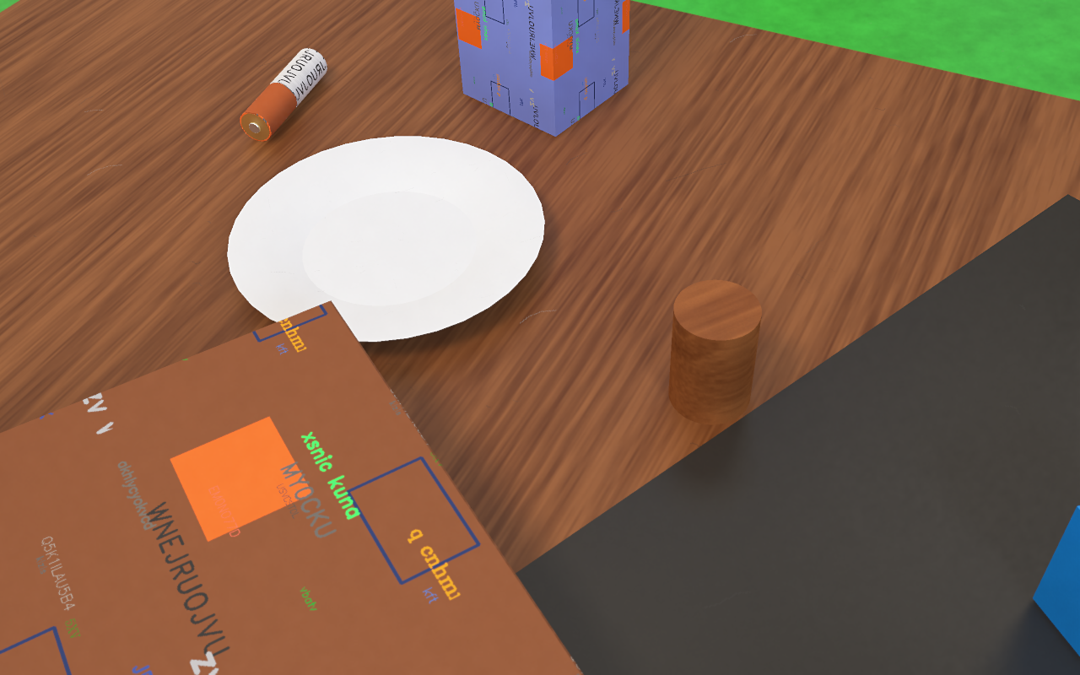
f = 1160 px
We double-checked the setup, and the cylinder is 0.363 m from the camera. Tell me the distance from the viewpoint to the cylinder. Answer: It's 0.363 m away.
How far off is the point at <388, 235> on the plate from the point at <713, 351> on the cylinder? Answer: I get 0.155 m.
